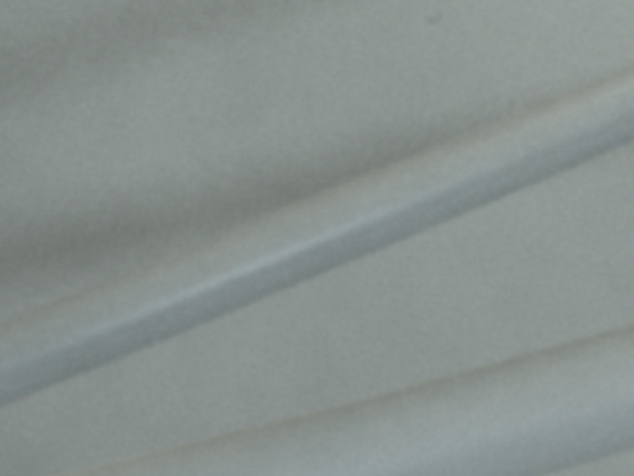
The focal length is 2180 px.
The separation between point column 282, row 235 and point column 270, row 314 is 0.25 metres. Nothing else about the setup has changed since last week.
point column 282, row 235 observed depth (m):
0.15
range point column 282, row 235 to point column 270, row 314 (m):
0.25
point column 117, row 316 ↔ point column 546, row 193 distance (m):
0.26
